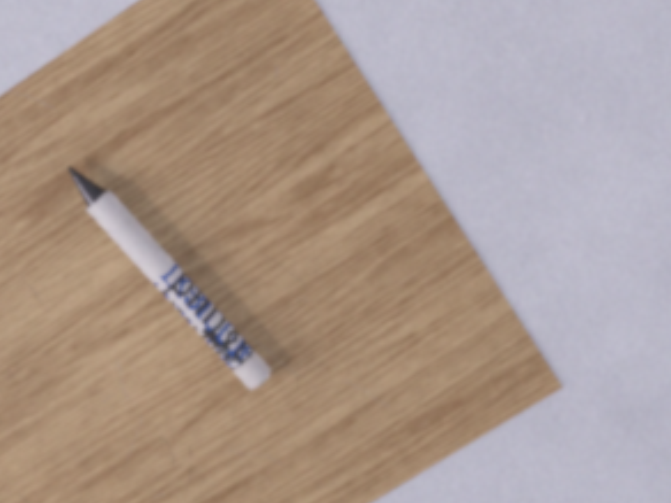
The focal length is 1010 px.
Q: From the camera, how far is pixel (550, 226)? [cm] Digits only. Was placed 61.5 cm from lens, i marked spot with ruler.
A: 61.5
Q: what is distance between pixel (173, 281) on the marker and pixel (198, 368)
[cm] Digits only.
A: 6.3
